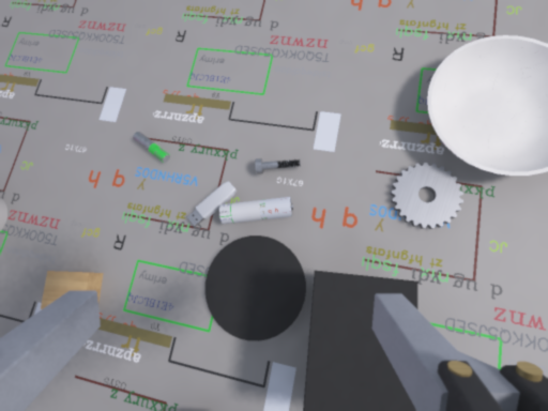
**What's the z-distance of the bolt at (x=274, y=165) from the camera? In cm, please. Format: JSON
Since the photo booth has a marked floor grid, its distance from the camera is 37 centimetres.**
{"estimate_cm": 37}

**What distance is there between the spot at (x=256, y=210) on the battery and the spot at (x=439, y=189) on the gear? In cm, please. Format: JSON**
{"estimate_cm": 19}

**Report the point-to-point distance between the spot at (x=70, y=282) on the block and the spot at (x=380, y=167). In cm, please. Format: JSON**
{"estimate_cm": 36}

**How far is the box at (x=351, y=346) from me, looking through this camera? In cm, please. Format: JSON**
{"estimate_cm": 24}

